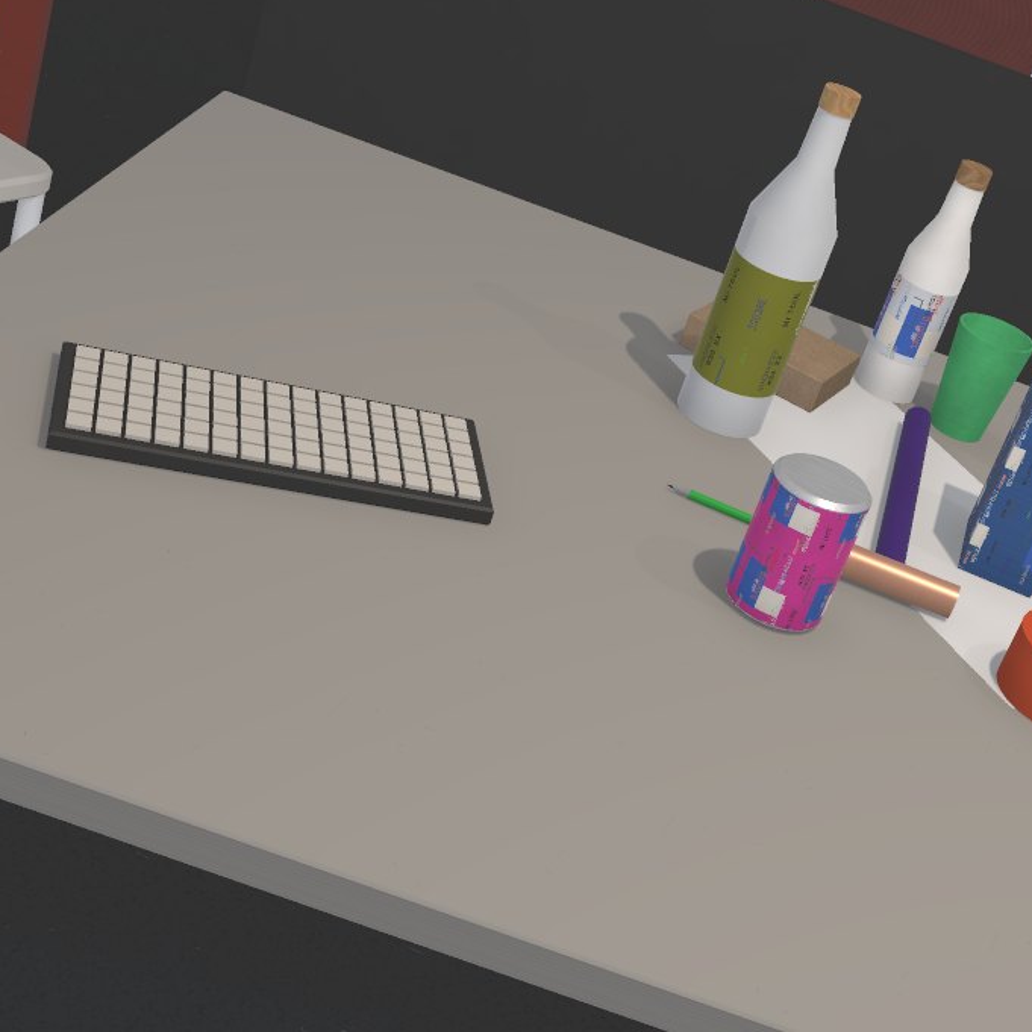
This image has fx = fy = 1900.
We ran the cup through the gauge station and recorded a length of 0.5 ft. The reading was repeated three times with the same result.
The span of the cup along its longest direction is 0.5 ft.
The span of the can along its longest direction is 0.5 ft.
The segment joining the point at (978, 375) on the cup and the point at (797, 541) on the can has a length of 2 ft.
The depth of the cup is 7.3 ft.
